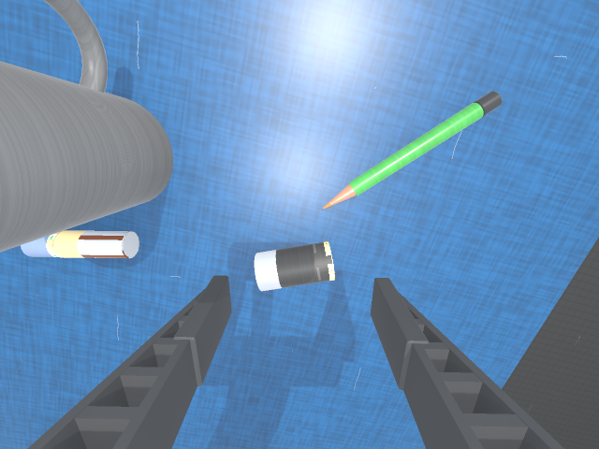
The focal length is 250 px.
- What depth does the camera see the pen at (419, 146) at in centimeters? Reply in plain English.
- The pen at (419, 146) sits 15 cm from the camera.
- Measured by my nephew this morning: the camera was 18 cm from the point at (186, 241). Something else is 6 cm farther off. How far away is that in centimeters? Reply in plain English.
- That would be 24 cm.
